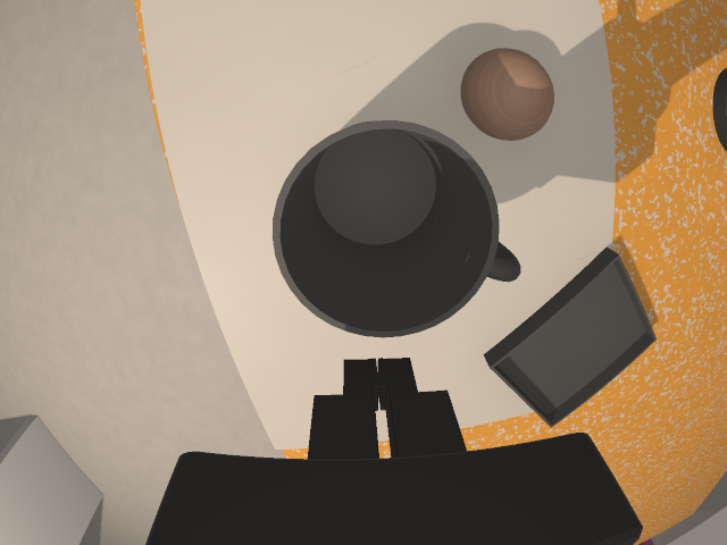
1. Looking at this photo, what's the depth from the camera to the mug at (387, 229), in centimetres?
24.6 centimetres
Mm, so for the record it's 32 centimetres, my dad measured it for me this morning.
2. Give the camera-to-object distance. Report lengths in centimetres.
32 centimetres
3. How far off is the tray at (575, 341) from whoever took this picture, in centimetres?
37.5 centimetres
